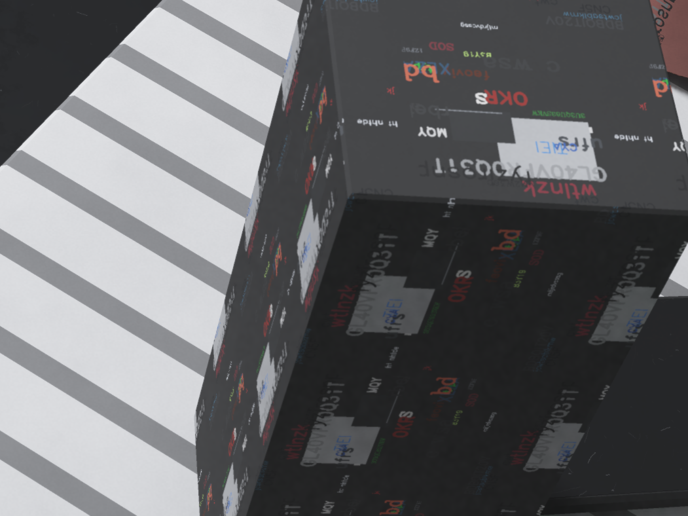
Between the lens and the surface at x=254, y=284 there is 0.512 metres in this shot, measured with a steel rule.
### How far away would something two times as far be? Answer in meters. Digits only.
1.024

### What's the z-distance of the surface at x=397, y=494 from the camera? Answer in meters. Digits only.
0.508

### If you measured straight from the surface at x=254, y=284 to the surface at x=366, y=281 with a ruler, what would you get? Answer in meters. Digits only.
0.083

